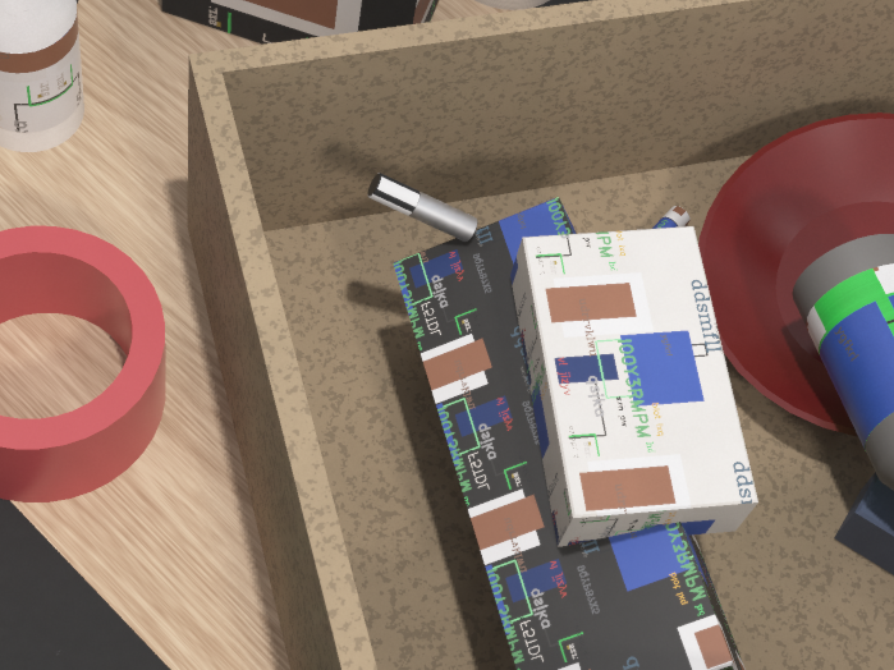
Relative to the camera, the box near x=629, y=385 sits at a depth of 0.596m.
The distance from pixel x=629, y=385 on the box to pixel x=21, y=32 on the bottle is 0.293m.
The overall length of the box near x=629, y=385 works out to 0.111m.
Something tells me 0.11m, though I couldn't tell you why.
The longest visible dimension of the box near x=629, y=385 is 0.111m.
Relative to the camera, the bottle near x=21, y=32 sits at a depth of 0.7m.
